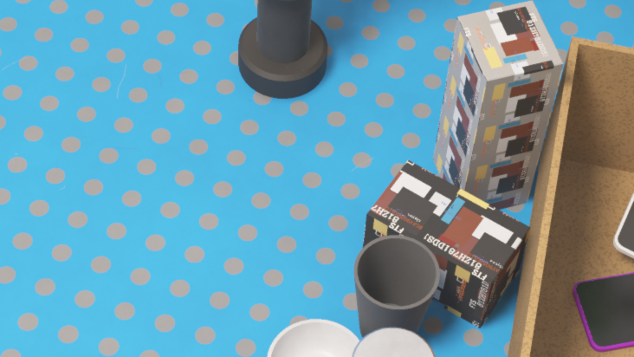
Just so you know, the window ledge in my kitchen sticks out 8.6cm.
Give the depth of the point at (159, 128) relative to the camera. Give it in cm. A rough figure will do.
156cm

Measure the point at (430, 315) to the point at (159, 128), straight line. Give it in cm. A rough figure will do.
31cm

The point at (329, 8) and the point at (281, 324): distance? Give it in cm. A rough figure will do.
36cm

